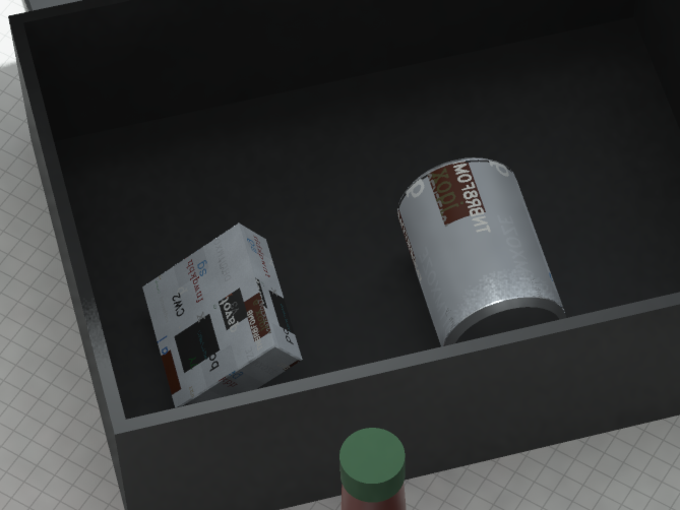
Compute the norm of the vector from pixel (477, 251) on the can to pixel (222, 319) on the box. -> 0.15 metres.
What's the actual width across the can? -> 0.07 metres.
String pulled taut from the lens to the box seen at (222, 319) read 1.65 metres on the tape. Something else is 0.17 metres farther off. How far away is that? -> 1.82 metres.
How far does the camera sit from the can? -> 1.64 metres.
